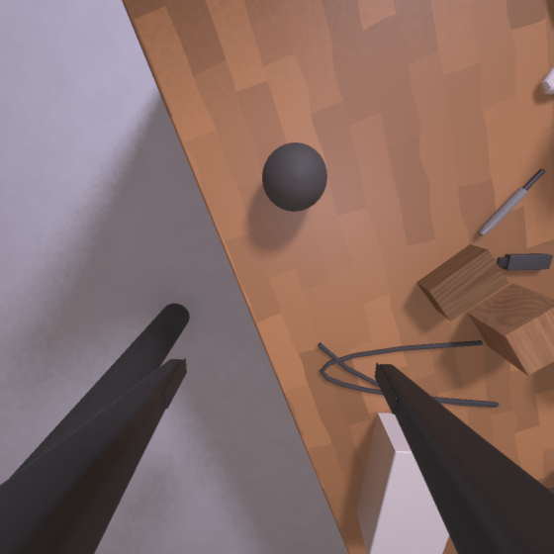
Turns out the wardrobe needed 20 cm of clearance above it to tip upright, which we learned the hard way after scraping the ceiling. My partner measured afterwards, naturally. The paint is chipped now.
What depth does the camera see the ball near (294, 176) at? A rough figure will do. ~17 cm.
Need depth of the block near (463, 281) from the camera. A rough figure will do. ~21 cm.
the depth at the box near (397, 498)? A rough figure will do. ~25 cm.
